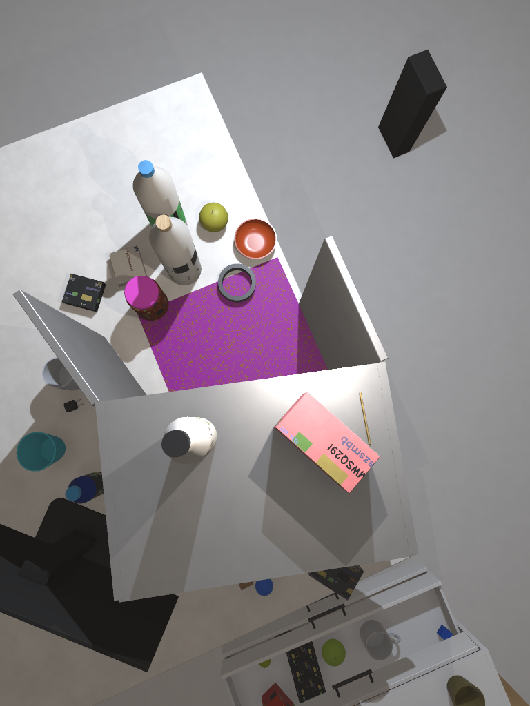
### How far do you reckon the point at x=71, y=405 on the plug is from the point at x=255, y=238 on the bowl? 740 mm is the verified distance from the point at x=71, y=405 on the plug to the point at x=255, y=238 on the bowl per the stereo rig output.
740 mm

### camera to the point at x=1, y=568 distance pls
It's 1086 mm away.

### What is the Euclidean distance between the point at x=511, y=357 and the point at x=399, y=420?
I get 688 mm.

